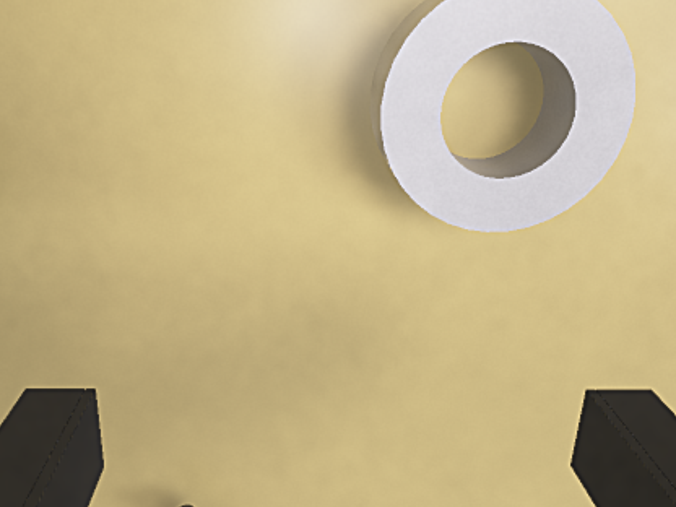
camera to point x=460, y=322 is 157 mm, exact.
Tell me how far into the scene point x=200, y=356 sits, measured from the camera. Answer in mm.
155

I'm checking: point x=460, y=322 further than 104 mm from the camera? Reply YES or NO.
YES

